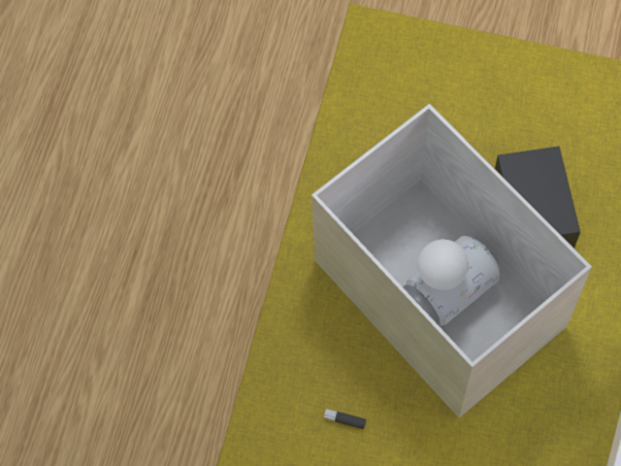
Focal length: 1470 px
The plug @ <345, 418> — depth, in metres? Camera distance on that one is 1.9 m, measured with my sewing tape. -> 1.9 m
